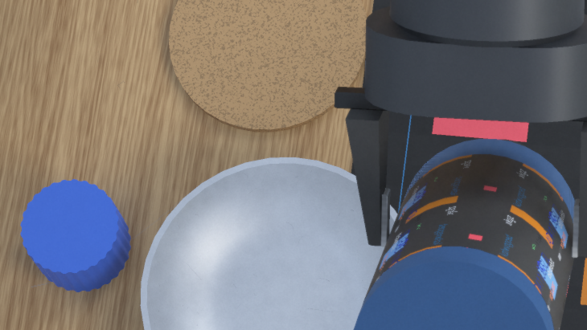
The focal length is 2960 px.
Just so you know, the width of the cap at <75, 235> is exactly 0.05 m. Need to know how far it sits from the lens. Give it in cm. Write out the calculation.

Actual size = 5.0 cm (your figure)
Edge pixels: (36, 265), (115, 206)
Apparent size = √((115 − 36)² + (265 − 206)²) = 99 px
Distance = focal length × actual size / apparent size = 2960 × 5.0 / 99 = 149.5 cm
